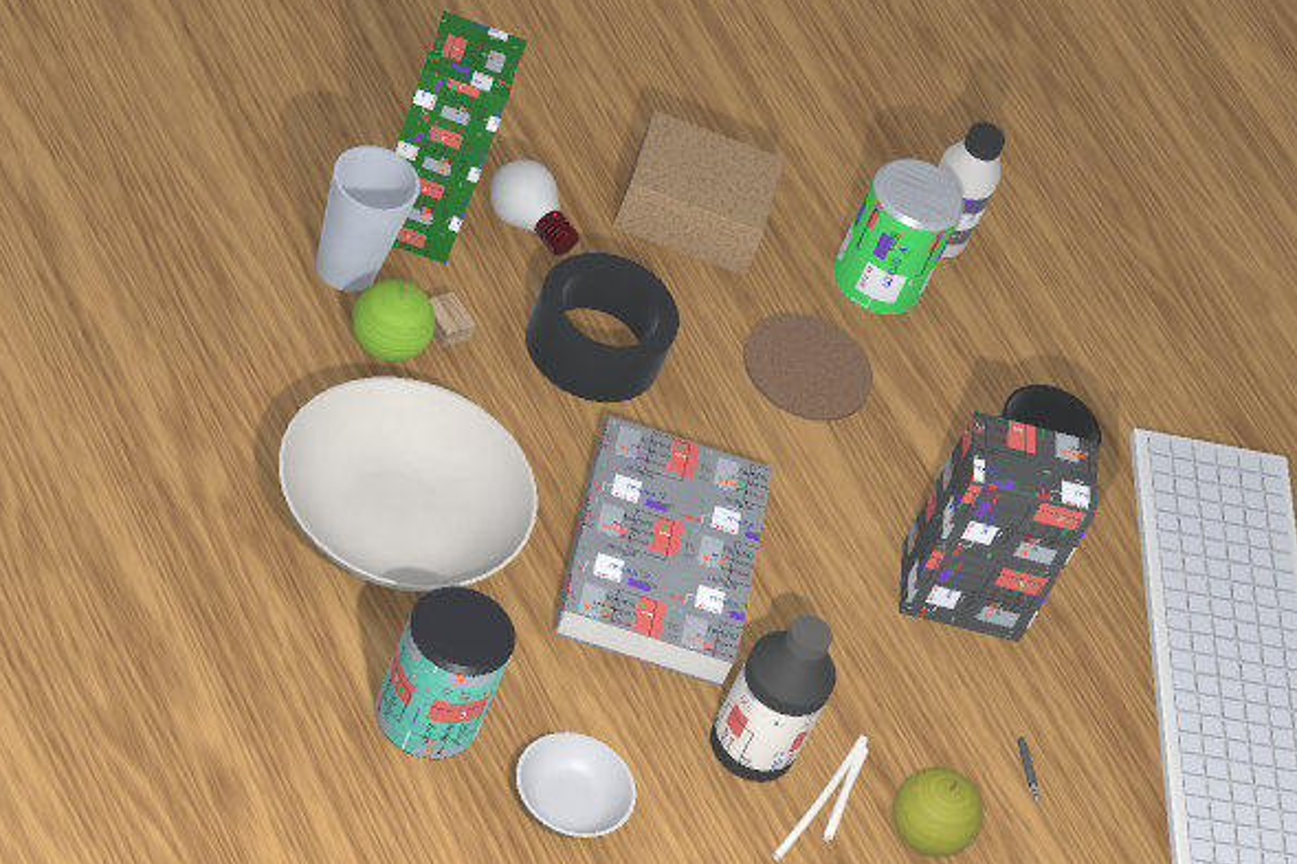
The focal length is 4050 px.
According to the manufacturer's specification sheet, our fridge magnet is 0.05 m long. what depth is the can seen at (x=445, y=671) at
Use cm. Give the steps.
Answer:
Actual span ≈ 12.6 cm
Endpoints: (410, 753), (479, 591)
Span in the image = √((479 − 410)² + (753 − 591)²) = 176 px
Distance from the camera = focal length × actual span / span in the image = 4050 × 12.6 / 176 = 289.9 cm
